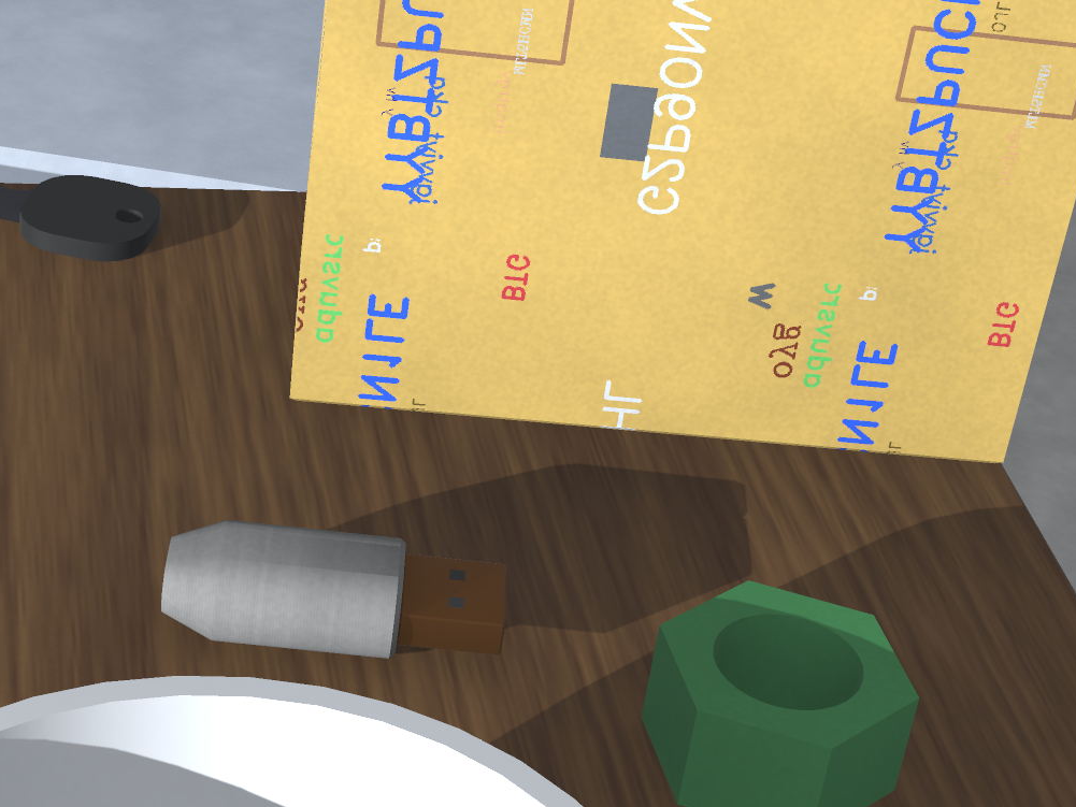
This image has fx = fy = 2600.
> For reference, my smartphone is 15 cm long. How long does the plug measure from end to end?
about 3.9 cm
